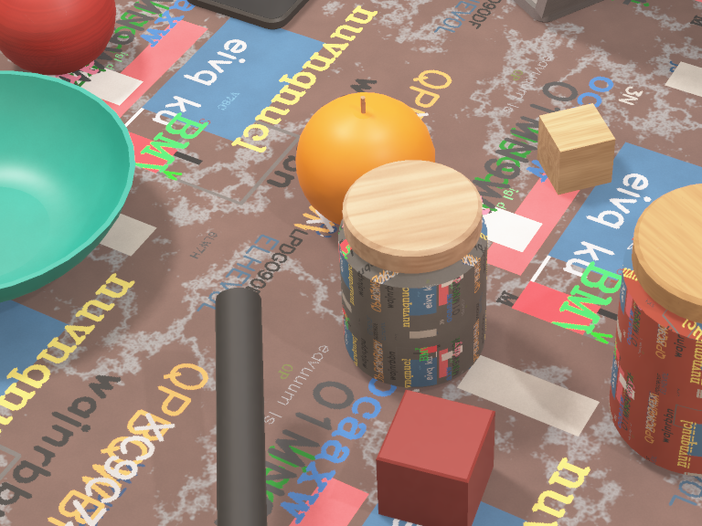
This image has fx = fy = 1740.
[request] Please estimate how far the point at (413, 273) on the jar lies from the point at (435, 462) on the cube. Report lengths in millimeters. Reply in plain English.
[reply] Just about 90 mm.
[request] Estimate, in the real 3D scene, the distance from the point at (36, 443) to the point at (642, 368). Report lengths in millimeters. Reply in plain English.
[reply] It comes to 297 mm.
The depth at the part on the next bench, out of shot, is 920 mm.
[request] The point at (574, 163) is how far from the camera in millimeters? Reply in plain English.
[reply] 948 mm.
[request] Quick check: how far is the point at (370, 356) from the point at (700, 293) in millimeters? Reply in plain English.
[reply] Somewhere around 182 mm.
